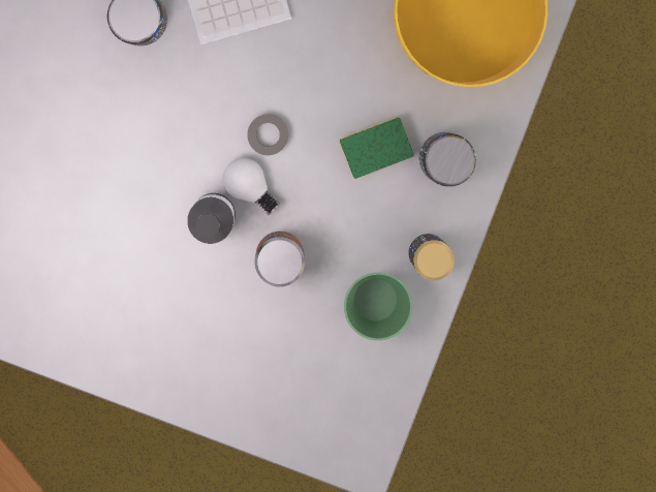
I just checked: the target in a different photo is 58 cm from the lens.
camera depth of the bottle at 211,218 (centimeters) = 279
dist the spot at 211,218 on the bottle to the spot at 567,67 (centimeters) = 129
